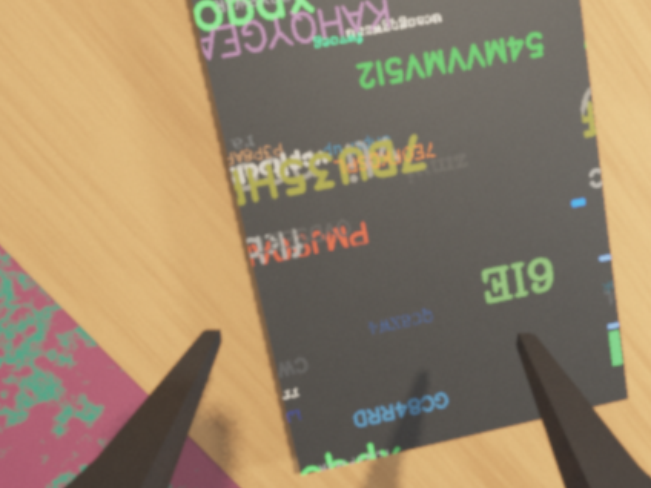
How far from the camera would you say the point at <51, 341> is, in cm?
22 centimeters
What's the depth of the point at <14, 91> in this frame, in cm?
20.4 centimeters
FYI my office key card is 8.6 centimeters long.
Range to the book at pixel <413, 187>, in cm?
19.8 centimeters
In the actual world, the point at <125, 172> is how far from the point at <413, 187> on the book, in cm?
10.9 centimeters
